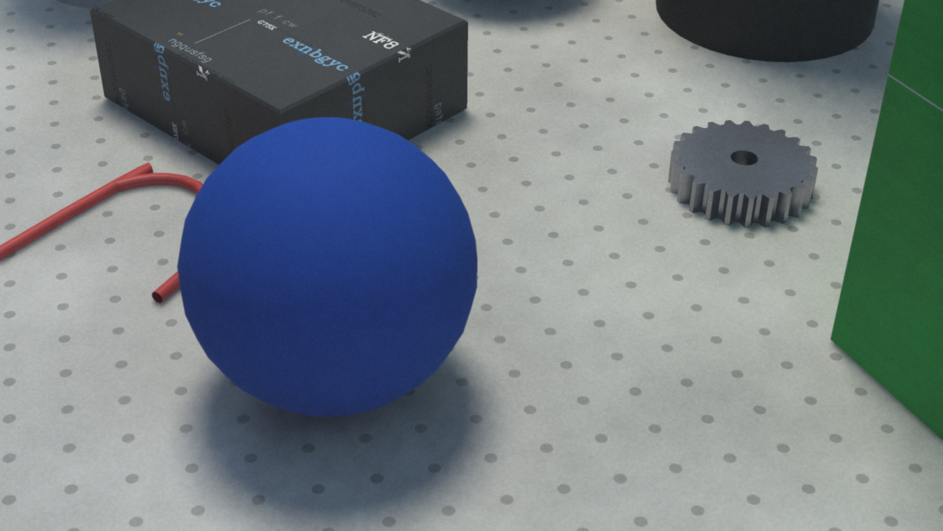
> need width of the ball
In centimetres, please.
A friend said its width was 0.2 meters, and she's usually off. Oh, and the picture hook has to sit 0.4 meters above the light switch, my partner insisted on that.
6.4
